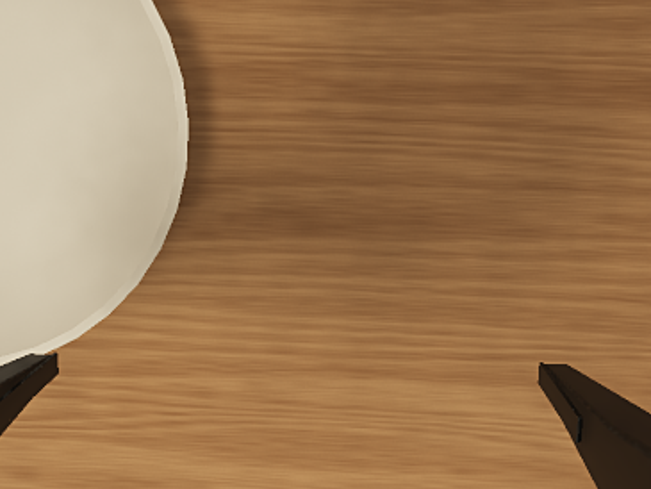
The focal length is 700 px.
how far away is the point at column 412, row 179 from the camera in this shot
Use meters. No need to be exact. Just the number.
0.23
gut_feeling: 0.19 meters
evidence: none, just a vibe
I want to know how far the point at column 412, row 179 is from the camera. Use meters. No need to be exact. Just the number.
0.23
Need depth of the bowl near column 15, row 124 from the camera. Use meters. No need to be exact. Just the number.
0.23
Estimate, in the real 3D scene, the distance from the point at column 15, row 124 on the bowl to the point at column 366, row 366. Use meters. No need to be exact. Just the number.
0.14
